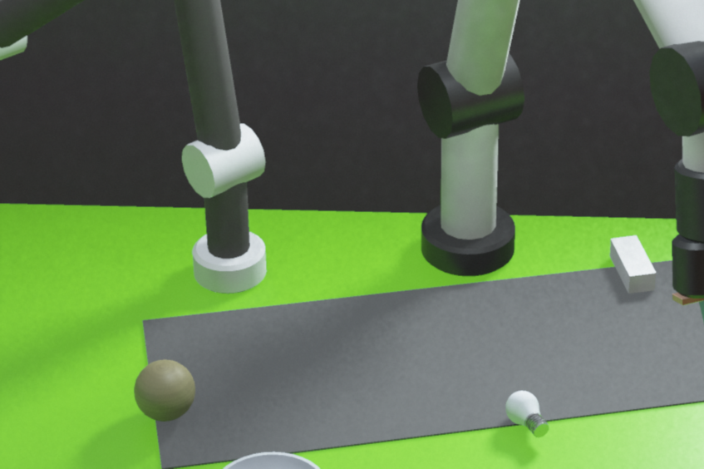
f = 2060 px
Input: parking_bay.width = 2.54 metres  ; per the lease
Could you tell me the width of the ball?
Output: ~0.06 metres
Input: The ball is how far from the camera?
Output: ~1.88 metres
